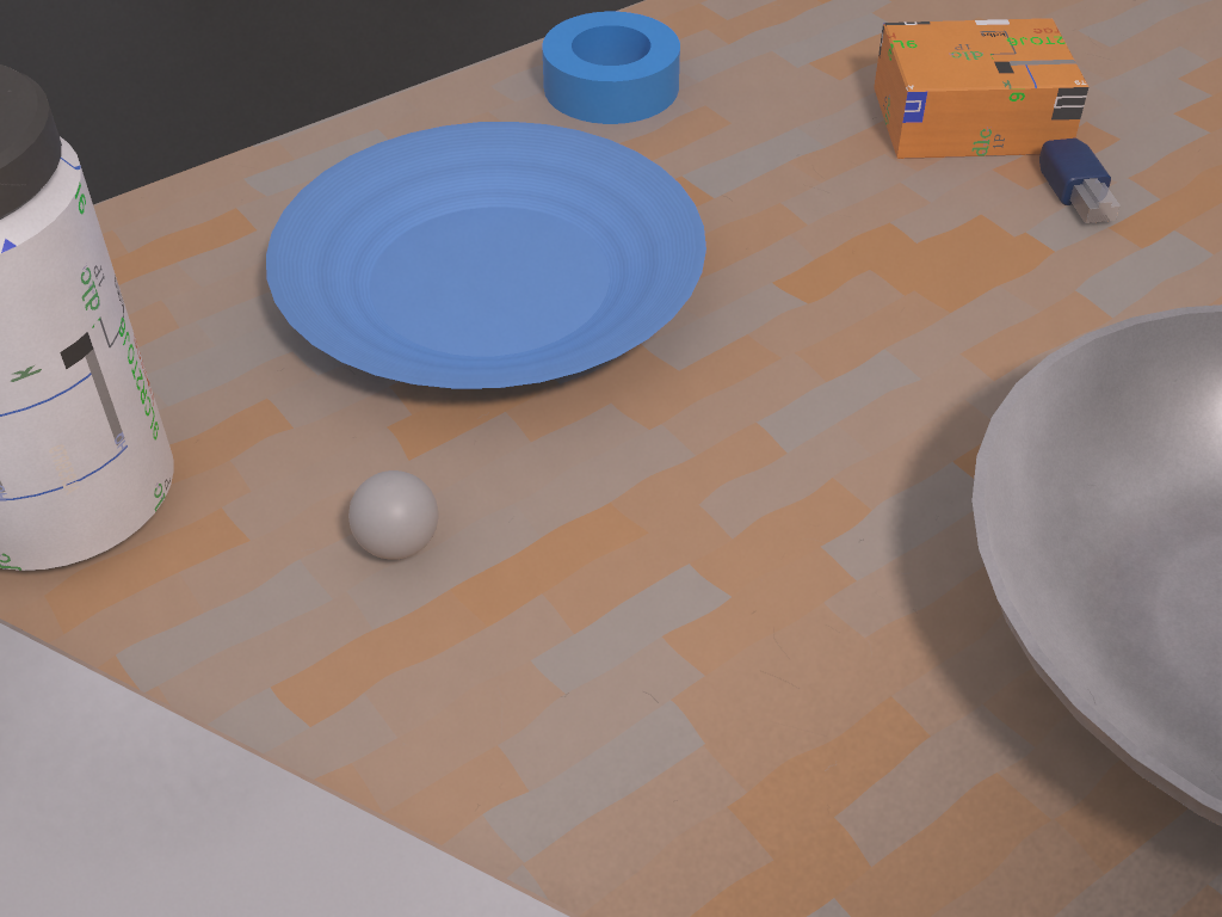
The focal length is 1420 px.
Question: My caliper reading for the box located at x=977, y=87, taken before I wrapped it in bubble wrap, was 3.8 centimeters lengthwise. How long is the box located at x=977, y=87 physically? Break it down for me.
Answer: Actual span = 3.8 cm, as given
So the length is 3.8 cm.
